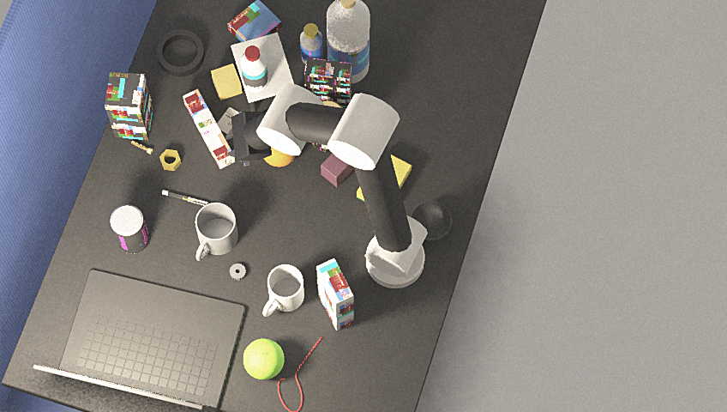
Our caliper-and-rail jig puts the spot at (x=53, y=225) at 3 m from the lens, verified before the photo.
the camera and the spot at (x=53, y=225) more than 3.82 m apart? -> No
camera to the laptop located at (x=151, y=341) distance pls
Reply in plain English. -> That's 2.48 m.
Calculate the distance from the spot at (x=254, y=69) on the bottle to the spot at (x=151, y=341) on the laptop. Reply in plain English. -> It comes to 0.42 m.
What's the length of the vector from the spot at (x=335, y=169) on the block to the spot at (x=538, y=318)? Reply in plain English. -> 0.71 m
